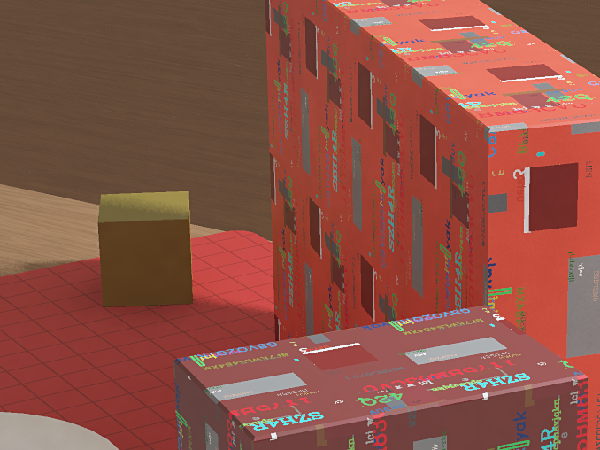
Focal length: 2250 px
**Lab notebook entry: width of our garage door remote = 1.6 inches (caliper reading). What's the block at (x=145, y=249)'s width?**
1.8 inches

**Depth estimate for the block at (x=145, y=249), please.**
44.5 inches

